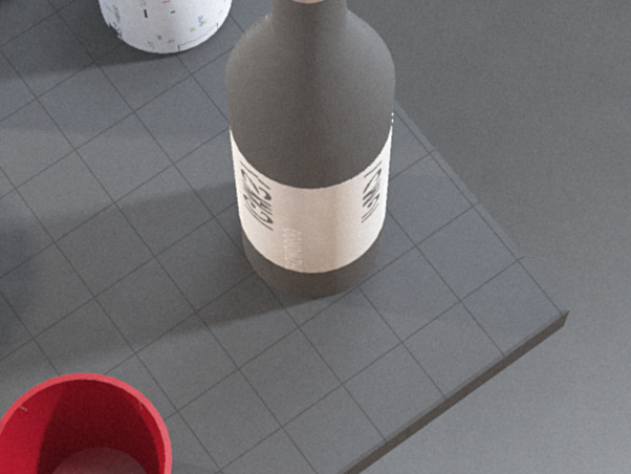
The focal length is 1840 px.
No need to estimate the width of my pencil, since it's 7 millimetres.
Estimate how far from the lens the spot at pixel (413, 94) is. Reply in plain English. In camera coordinates, the spot at pixel (413, 94) has a depth of 1944 millimetres.
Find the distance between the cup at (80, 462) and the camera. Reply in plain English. Seen from the camera, the cup at (80, 462) lies at a depth of 944 millimetres.
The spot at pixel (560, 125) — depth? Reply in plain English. The camera is separated from the spot at pixel (560, 125) by 1930 millimetres.
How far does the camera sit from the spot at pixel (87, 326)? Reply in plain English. The camera is separated from the spot at pixel (87, 326) by 975 millimetres.
